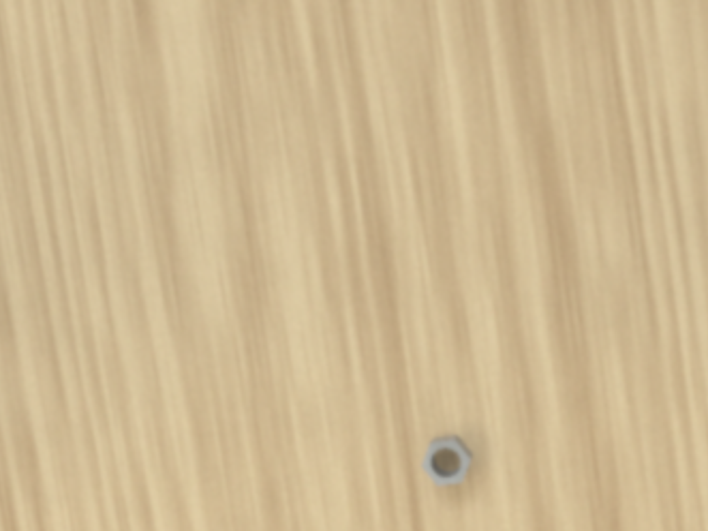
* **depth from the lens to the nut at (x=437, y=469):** 215 mm
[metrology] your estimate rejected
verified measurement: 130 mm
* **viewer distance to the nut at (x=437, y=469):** 130 mm
